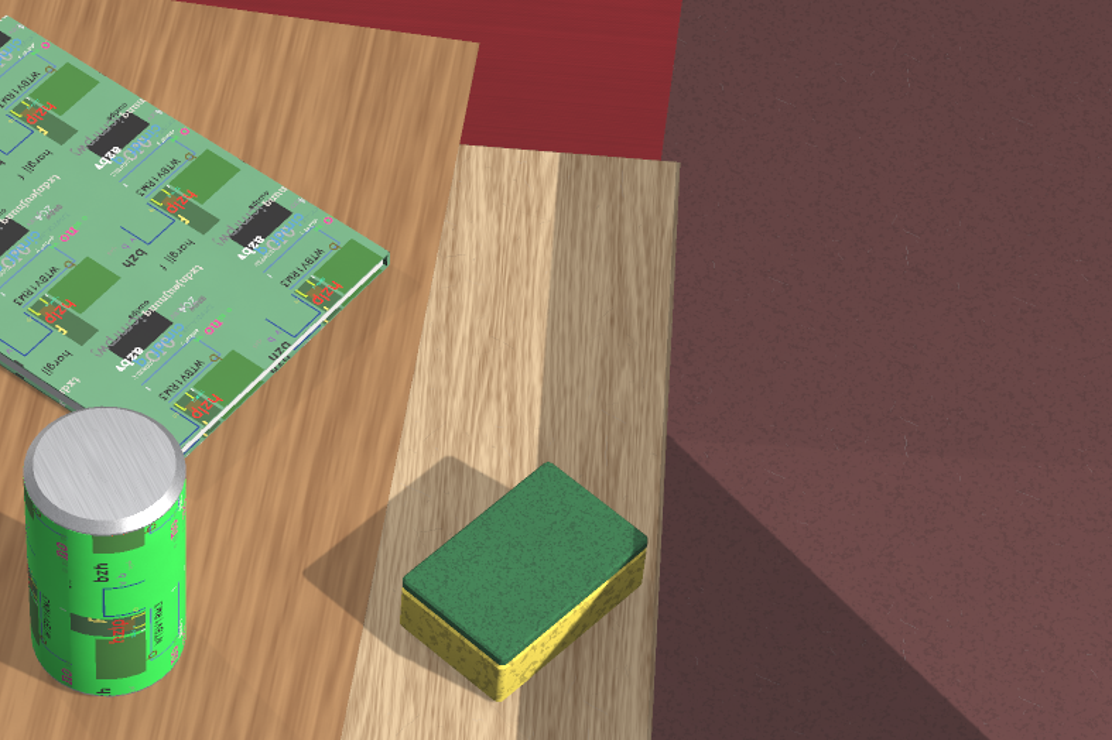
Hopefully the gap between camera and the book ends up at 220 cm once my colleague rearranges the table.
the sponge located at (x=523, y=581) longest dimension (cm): 10
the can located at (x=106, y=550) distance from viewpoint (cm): 173
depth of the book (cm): 195
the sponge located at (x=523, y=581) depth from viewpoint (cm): 181
